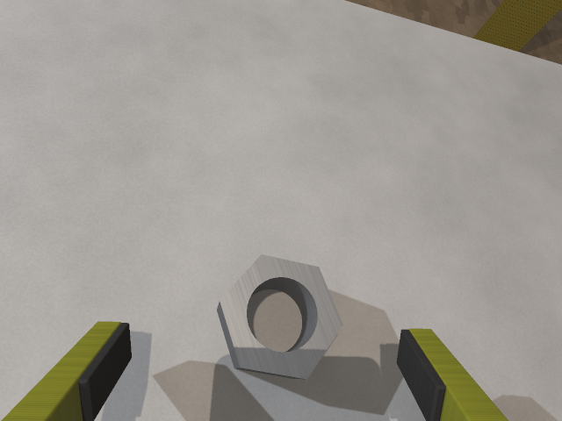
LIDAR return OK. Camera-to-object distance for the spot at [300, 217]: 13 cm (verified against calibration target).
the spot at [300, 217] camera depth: 13 cm
